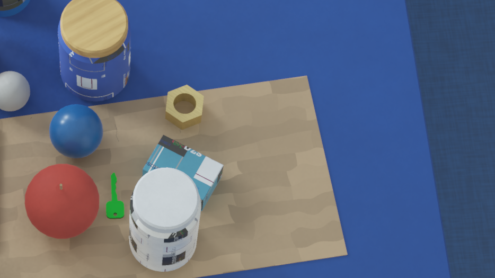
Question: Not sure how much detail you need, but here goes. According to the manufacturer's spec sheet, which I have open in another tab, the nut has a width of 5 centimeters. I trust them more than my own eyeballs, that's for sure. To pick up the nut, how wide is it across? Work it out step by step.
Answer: Physical span ≈ 5.0 cm (from the question)
Answer: 5.0 cm
